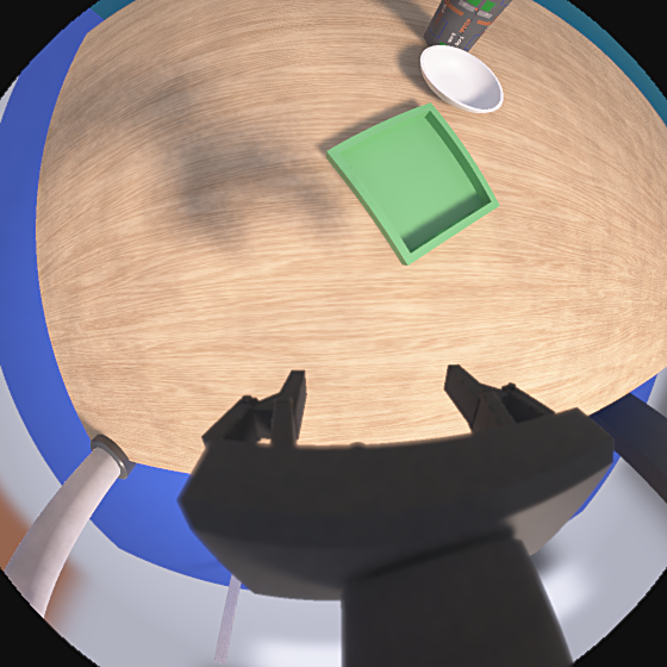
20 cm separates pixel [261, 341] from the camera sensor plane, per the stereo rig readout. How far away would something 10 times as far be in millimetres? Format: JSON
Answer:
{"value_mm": 2000}
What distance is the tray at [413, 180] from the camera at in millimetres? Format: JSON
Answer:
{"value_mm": 162}
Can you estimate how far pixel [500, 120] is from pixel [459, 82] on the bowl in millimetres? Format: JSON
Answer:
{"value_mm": 53}
